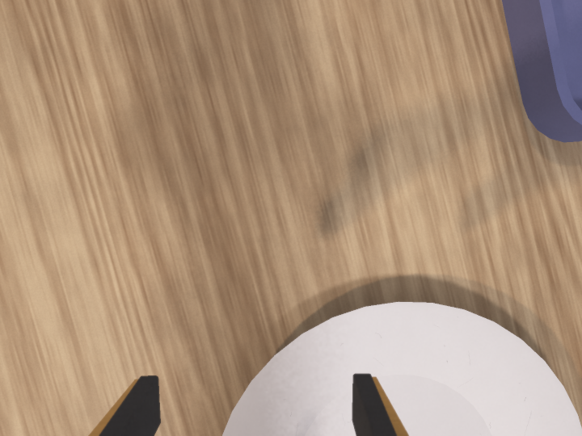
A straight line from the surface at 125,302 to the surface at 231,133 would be 11.1 centimetres long.
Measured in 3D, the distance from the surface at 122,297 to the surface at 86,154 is 8.1 centimetres.
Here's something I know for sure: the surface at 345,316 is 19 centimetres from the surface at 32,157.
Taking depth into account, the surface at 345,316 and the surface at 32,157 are 19 centimetres apart.
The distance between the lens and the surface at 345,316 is 19.4 centimetres.
